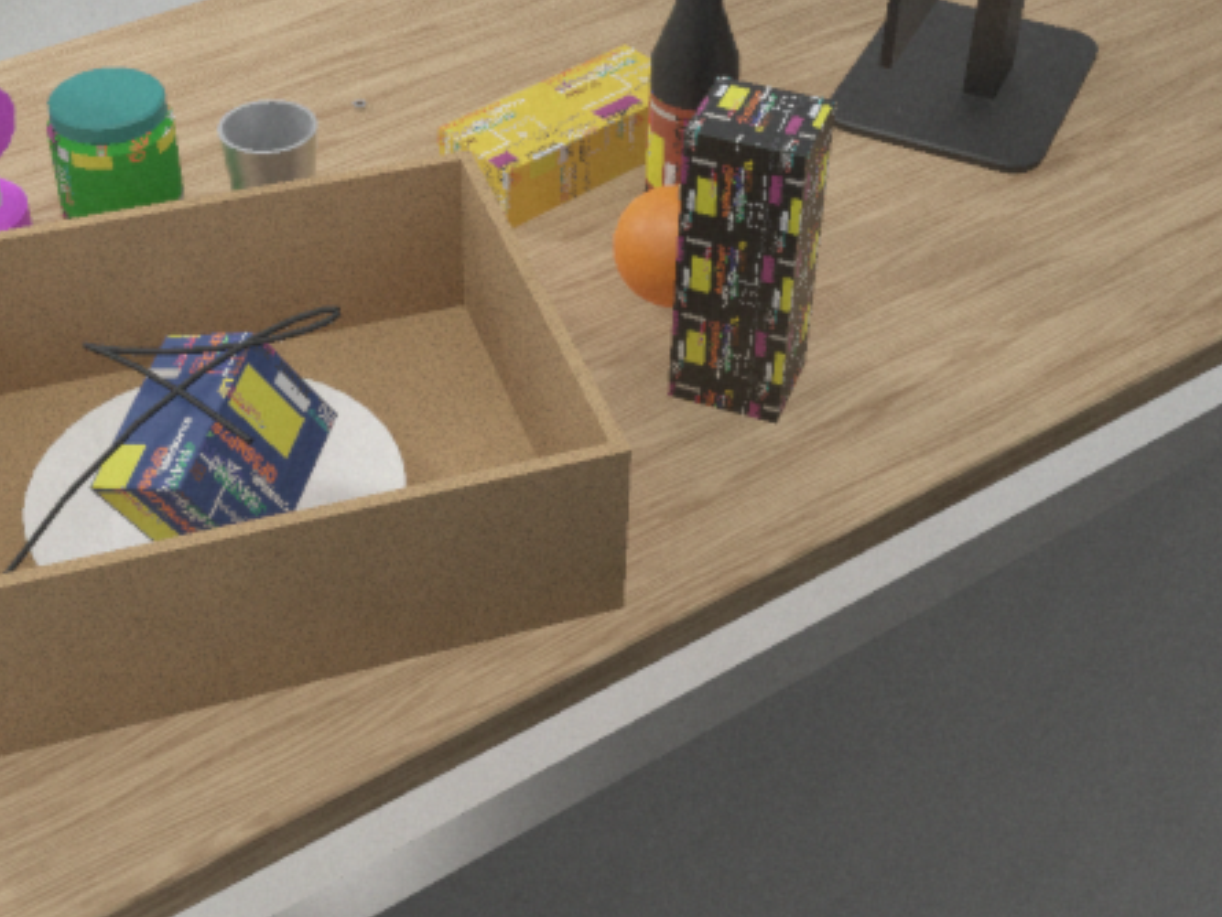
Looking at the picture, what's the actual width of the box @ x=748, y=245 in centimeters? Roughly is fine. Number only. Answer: 8
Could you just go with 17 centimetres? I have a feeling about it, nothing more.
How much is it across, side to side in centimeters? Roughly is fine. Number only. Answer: 8
